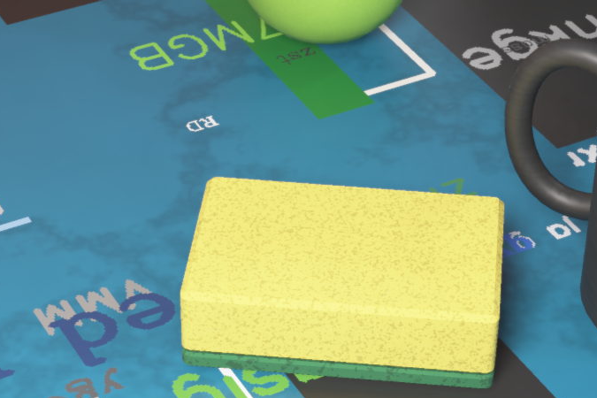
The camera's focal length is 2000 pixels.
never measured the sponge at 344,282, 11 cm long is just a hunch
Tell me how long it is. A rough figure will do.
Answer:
10 cm.
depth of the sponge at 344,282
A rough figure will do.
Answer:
66 cm.
